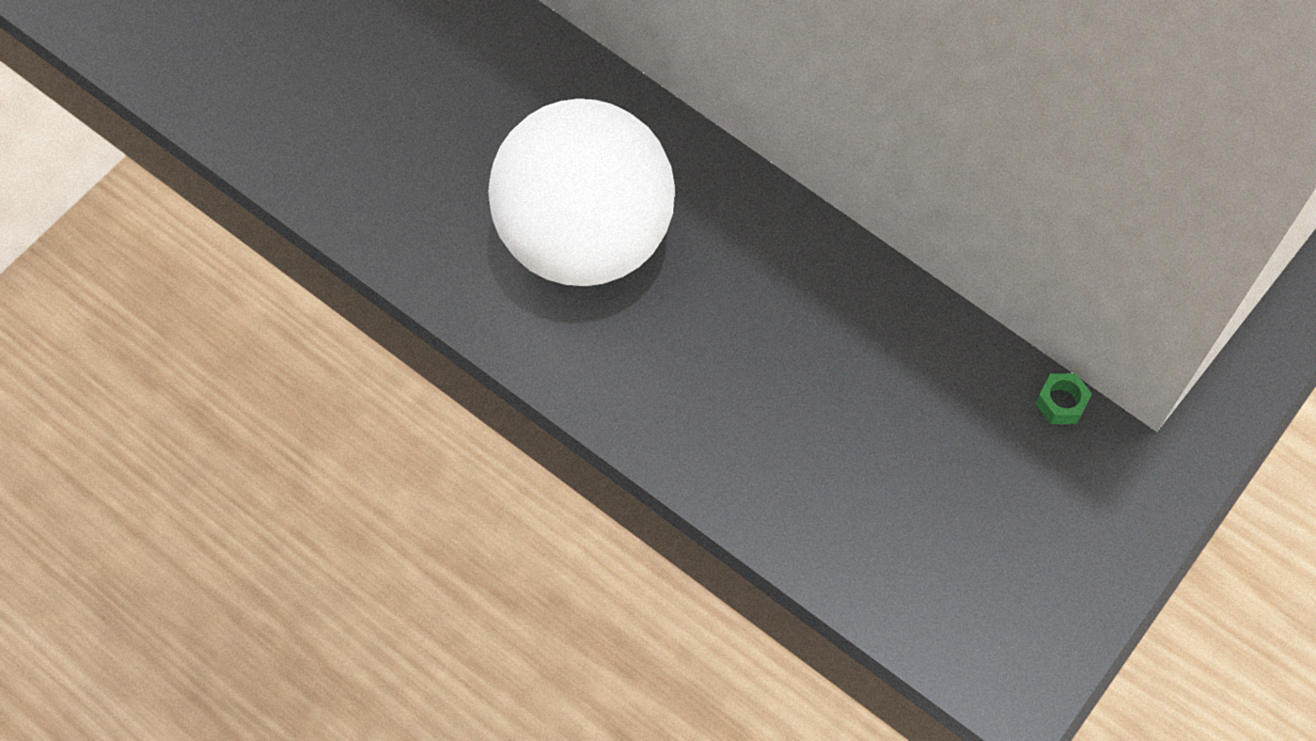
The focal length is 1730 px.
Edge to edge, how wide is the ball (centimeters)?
about 3.9 cm
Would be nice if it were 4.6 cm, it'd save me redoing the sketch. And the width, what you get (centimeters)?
about 3.9 cm
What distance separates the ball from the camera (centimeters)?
about 35.1 cm
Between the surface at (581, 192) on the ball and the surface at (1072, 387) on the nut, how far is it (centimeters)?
about 11.3 cm
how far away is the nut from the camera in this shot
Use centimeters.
about 36.9 cm
